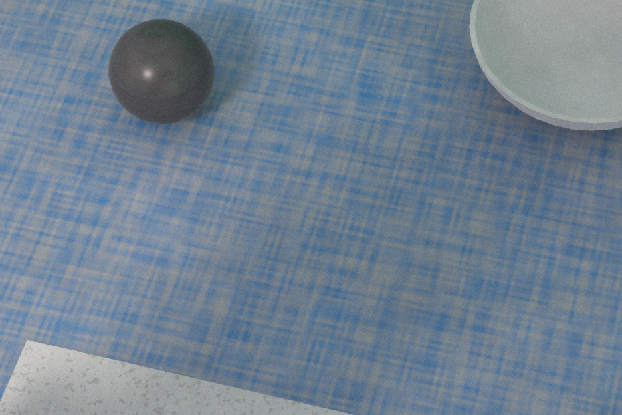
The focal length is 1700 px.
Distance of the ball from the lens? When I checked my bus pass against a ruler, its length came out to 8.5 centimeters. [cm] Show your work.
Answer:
Actual size ≈ 5.5 cm
Opposite edges: (108, 71), (214, 71)
Size in pixels = 214 - 108 = 106 px
Distance from the camera = focal length × actual size / size in pixels = 1700 × 5.5 / 106 = 88.2 cm
